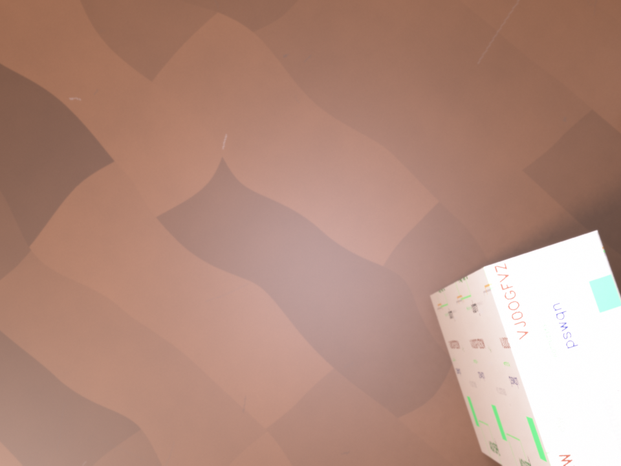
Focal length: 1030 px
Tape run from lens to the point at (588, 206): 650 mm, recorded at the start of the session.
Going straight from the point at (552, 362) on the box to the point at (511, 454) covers 113 mm.
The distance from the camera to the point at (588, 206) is 650 mm.
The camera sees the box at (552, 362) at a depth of 415 mm.
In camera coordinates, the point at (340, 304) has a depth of 646 mm.
